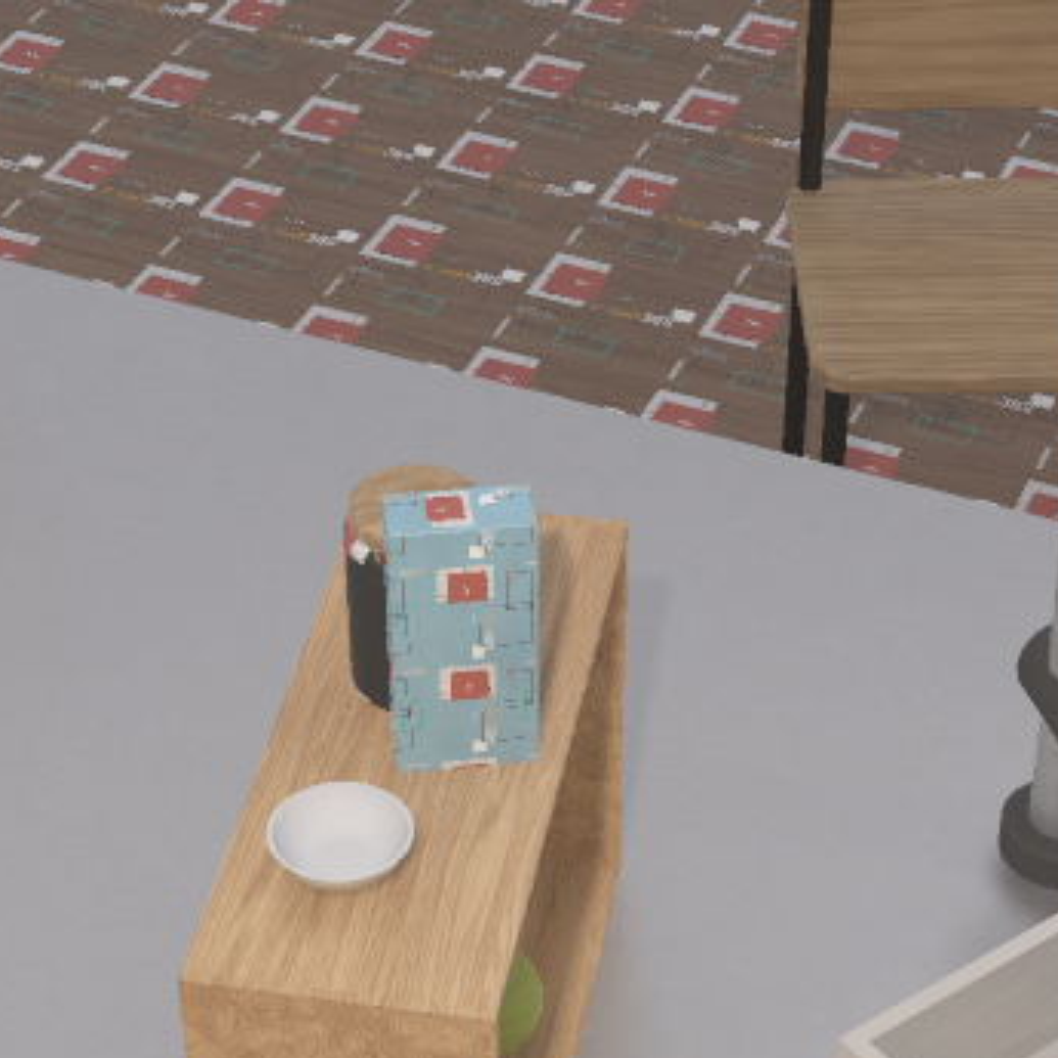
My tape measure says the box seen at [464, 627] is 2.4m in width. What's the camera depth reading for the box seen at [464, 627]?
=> 1.9m
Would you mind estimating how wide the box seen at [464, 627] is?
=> About 0.1m, going by the photo. Is 2.4m a typo?
